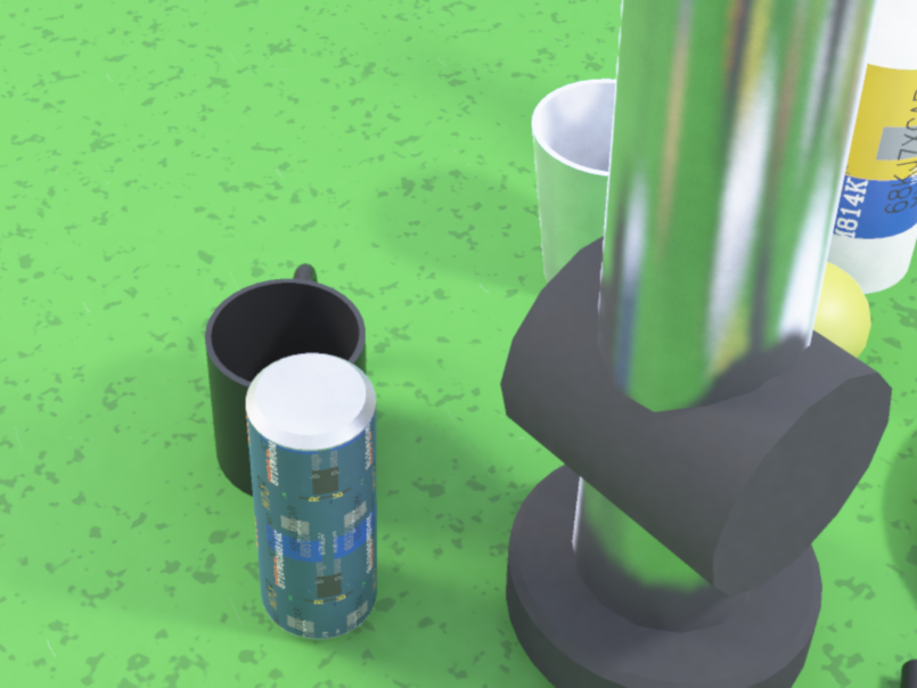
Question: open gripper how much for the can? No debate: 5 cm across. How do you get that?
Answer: Actual size ≈ 5.0 cm (your figure)
There's nothing to calculate: the width is 5.0 cm.
